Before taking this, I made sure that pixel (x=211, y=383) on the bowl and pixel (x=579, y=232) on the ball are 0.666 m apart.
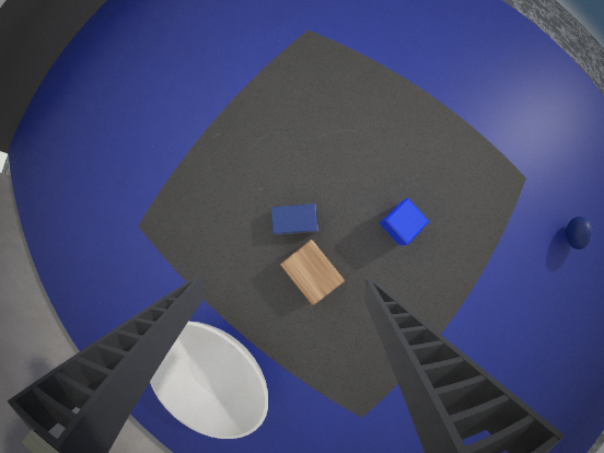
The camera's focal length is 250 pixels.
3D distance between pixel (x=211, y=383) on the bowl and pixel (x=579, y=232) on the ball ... 0.666 m
